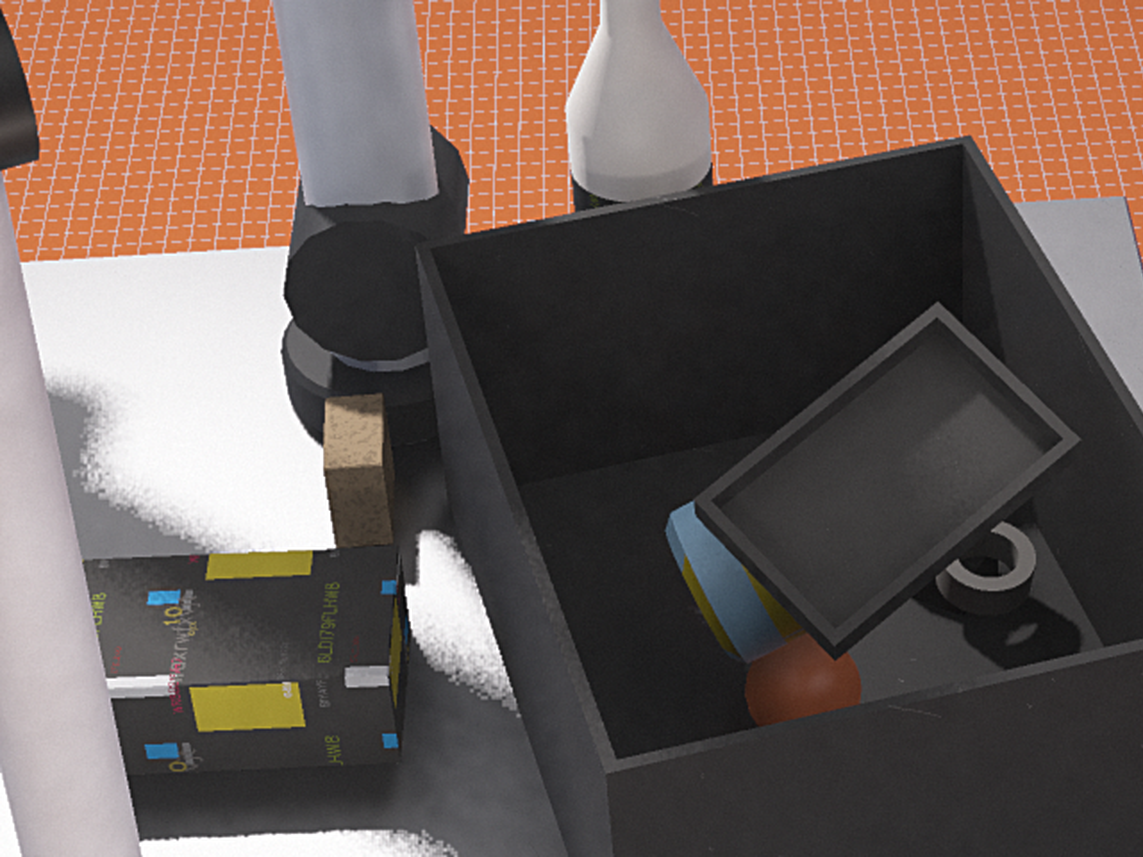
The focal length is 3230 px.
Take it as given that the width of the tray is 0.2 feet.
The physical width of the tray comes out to 0.2 feet.
